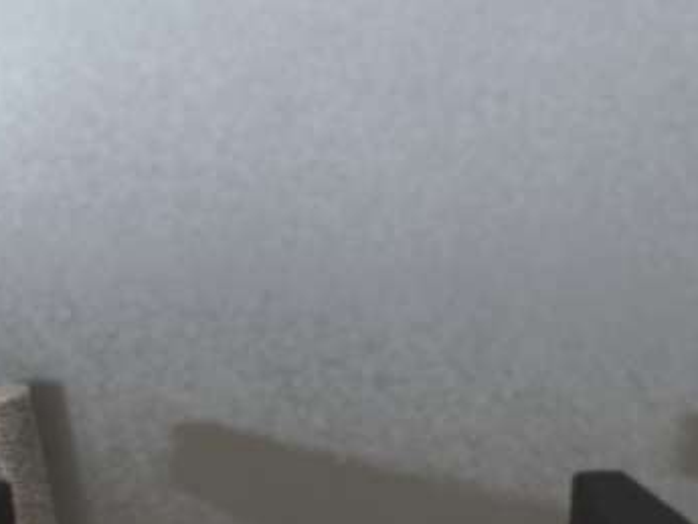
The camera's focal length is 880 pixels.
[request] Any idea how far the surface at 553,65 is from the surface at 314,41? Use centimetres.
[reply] 4.1 centimeters or so.
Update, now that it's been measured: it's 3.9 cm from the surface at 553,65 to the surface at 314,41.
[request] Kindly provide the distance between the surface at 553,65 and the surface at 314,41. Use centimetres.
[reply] Straight line: 3.9 centimeters.
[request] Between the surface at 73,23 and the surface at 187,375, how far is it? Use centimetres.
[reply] I get 6.3 centimeters.
